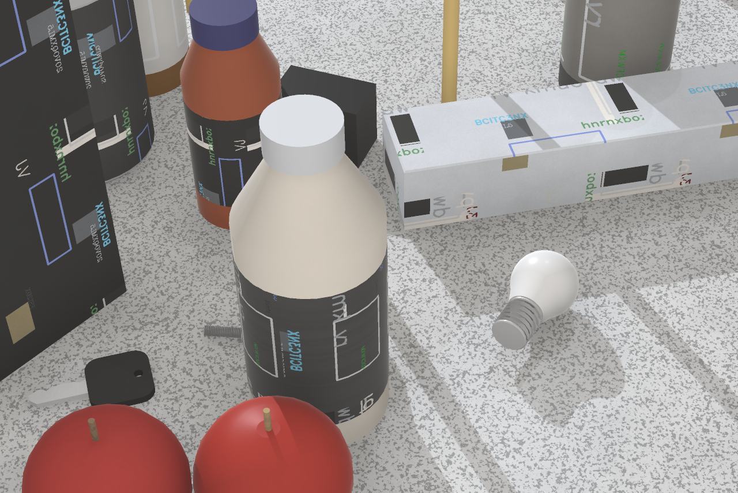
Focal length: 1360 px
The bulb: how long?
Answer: 47mm
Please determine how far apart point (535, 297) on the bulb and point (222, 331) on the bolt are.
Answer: 138mm
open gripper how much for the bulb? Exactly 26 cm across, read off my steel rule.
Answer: I think there's been a mix-up: it looks like 26mm, not 26 cm.
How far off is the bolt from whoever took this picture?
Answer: 601mm
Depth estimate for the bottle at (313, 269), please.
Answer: 488mm
